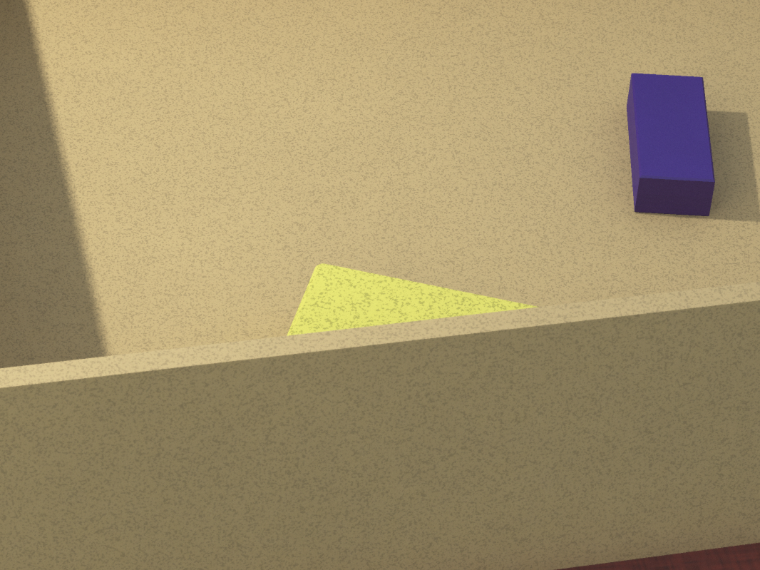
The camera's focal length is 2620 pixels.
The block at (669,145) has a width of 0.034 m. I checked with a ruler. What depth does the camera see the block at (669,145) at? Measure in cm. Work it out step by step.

Actual span ≈ 3.4 cm, as given
Endpoints: (629, 147), (709, 141)
Span in pixels = √((709 - 629)² + (147 - 141)²) = 80 px
Distance from the camera = focal length · actual span / span in pixels = 2620 · 3.4 / 80 = 111.3 cm
